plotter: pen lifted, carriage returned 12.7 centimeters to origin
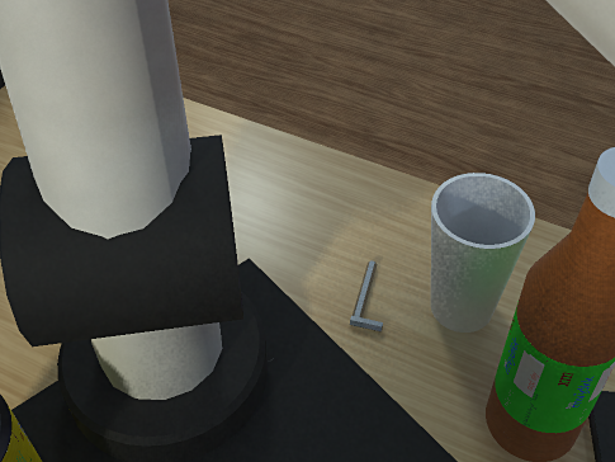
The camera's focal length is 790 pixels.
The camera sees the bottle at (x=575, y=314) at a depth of 39.5 centimeters.
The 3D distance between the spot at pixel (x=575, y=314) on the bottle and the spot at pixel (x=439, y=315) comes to 17.8 centimeters.
